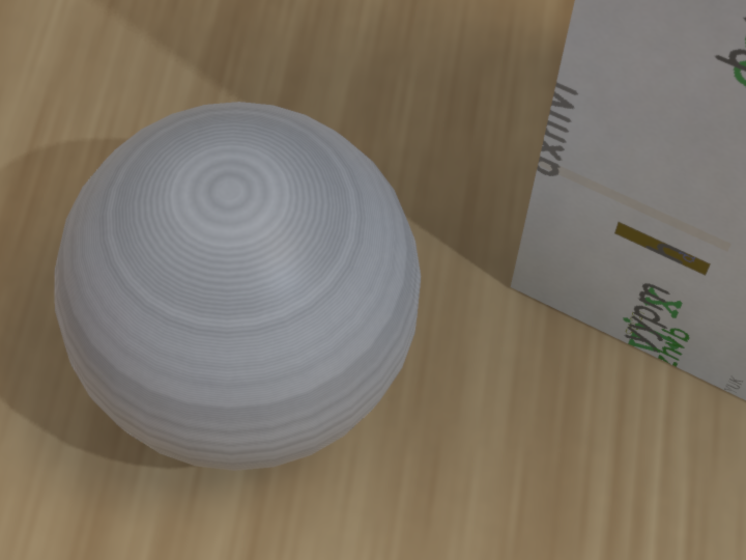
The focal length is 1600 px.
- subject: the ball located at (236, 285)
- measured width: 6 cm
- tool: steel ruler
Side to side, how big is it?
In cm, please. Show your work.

Physical size ≈ 6.0 cm (from the question)
Answer: 6.0 cm
